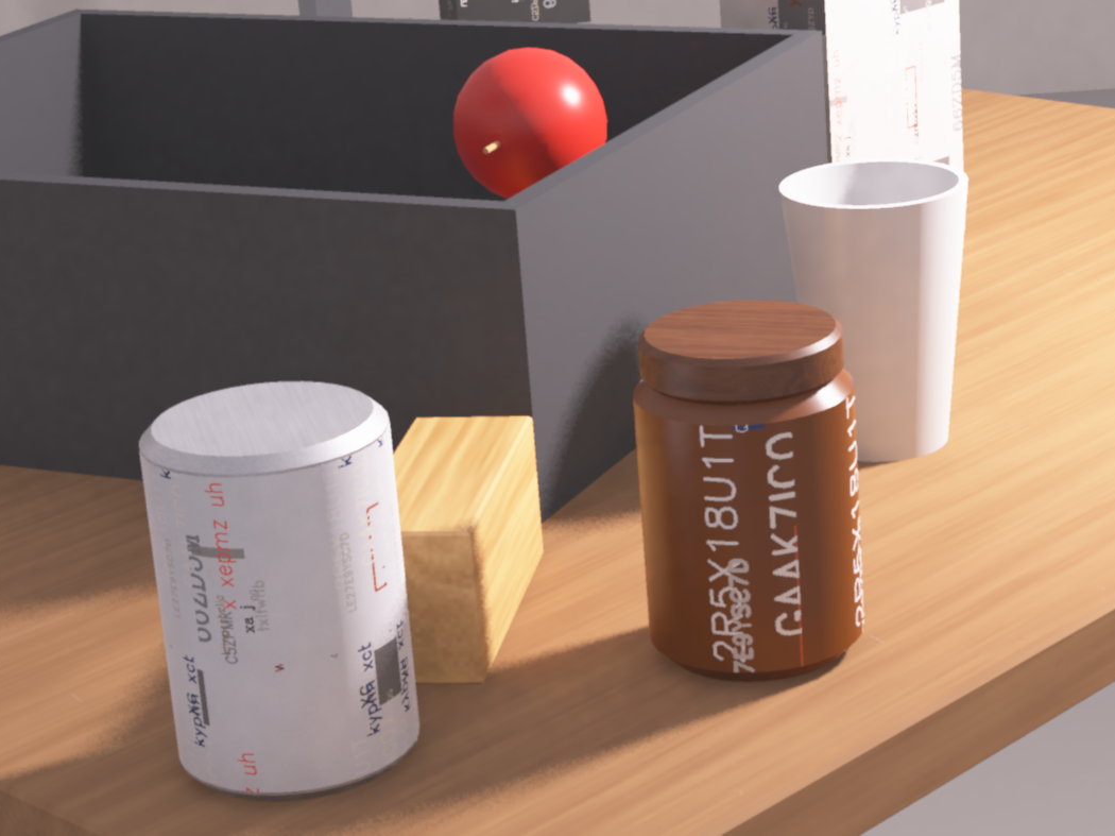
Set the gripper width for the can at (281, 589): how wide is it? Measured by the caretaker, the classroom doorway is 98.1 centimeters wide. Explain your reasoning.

Distance ≈ 85.7 cm
Edge pixels: (159, 605), (404, 577)
Size in pixels = √((404 − 159)² + (605 − 577)²) = 247 px
Focal length ≈ 2880 px
Actual size = distance × size in pixels / focal length = 85.7 × 247 / 2880 = 7.3 cm
